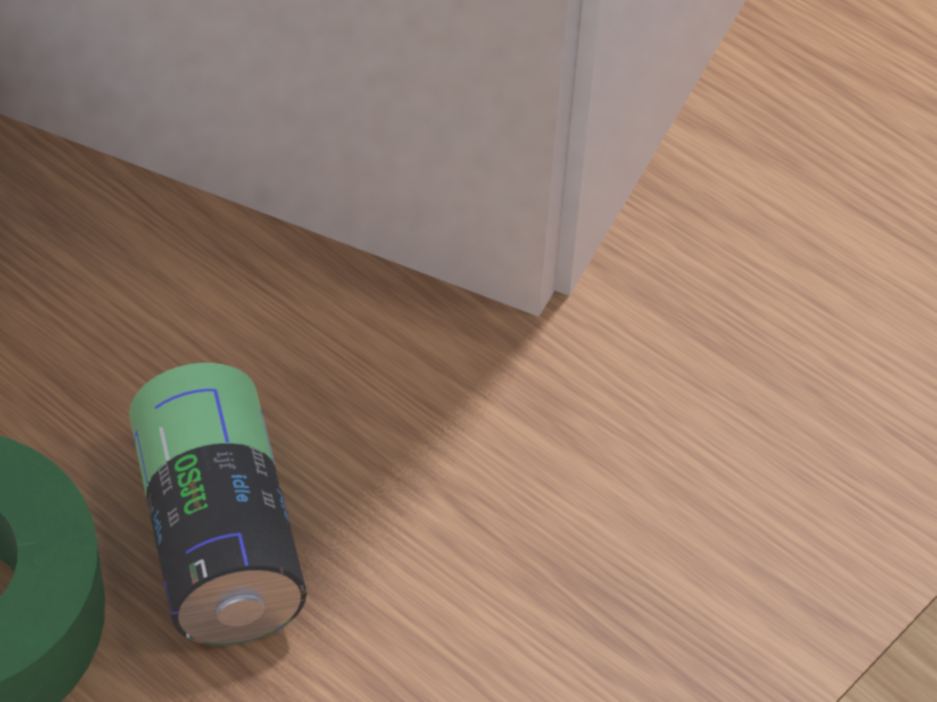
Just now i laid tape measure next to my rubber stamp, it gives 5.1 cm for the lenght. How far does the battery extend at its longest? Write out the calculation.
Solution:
Distance from the camera ≈ 46.9 cm
Edge pixels: (179, 366), (248, 641)
Size in pixels = √((248 - 179)² + (641 - 366)²) = 284 px
Focal length ≈ 2420 px
True size = distance from the camera · size in pixels / focal length = 46.9 · 284 / 2420 = 5.5 cm
